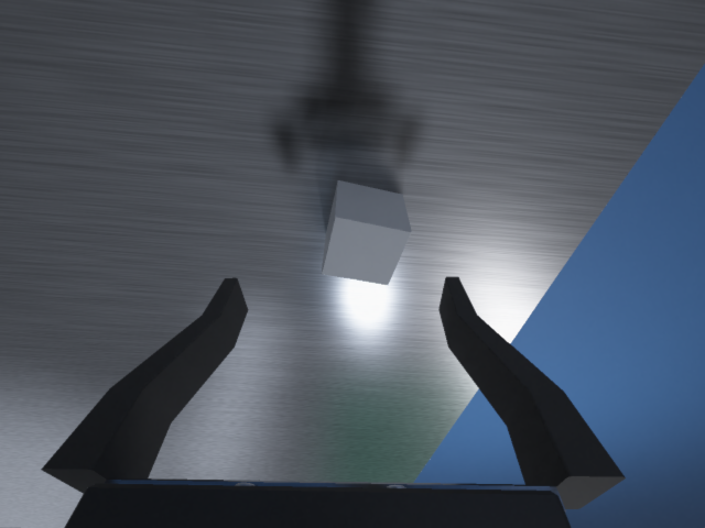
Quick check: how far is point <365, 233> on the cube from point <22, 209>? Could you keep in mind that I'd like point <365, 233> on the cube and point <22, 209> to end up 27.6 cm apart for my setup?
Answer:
Roughly 22.7 cm.
